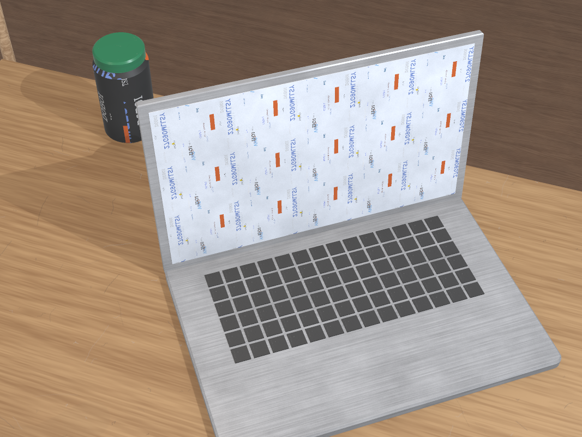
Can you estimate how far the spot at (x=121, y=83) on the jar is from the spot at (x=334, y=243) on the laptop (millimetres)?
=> 294 millimetres
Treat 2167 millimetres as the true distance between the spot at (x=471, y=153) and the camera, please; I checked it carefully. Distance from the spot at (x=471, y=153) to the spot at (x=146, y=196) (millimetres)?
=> 1312 millimetres
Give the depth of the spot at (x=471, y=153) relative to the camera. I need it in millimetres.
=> 2167 millimetres
